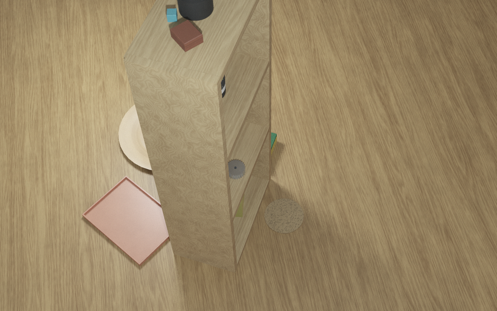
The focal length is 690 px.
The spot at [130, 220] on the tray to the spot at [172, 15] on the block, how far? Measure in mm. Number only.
753

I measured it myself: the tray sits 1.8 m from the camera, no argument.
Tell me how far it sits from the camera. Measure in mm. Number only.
1800

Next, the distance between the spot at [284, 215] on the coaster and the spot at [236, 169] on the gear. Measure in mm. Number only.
288

